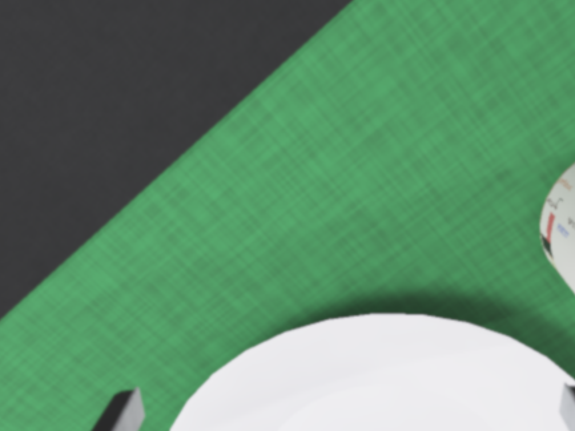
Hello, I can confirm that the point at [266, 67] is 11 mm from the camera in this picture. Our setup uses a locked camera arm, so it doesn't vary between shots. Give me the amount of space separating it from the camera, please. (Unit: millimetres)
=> Roughly 815 mm. The 11 mm figure must have the wrong number or unit.
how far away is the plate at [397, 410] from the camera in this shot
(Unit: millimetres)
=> 253 mm
